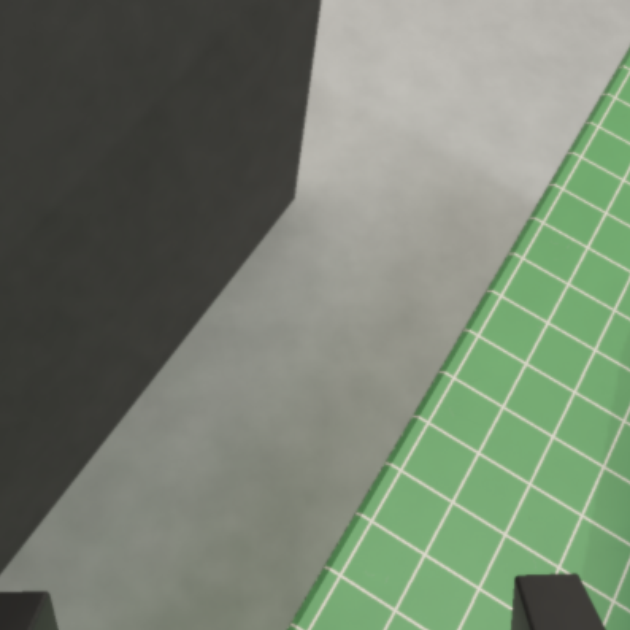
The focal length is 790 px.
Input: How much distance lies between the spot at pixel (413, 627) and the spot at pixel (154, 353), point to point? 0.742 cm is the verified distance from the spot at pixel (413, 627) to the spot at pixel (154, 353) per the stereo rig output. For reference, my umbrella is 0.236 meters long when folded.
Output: It looks closer to 0.742 meters, so I'd double-check that 0.742 cm.
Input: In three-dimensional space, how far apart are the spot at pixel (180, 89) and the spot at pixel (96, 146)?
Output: About 0.106 meters
